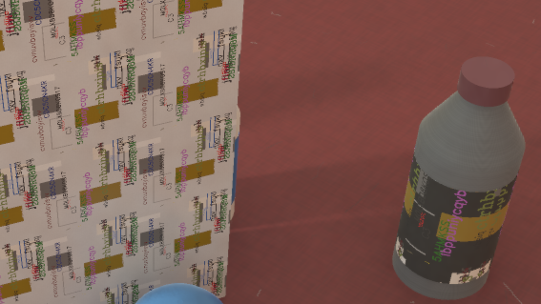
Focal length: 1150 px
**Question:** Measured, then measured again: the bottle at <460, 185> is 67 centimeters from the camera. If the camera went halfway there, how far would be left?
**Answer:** 33.5 centimeters

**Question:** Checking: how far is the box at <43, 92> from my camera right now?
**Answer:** 57 centimeters

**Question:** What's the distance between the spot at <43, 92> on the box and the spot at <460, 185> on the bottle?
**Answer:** 25.4 centimeters

